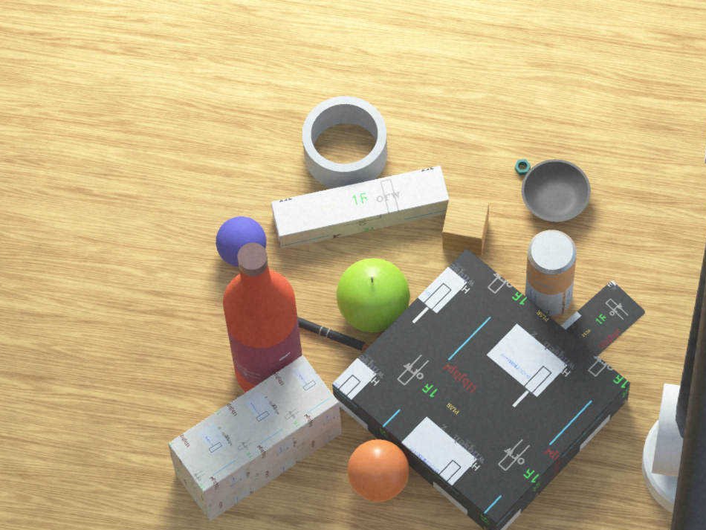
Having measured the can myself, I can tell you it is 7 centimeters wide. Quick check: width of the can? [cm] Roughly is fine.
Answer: According to the information above, 7 centimeters.
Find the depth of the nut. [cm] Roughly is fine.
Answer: 449 centimeters from the camera.
